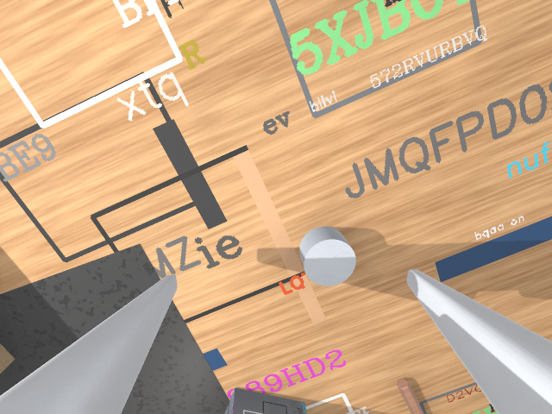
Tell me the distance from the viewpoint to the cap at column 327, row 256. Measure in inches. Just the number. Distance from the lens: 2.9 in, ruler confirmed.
2.9
